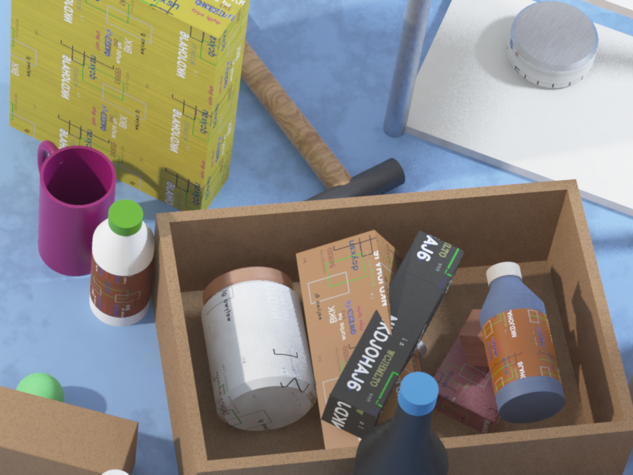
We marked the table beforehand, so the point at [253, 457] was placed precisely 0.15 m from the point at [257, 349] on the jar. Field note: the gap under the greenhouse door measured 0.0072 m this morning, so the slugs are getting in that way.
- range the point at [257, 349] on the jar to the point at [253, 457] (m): 0.15
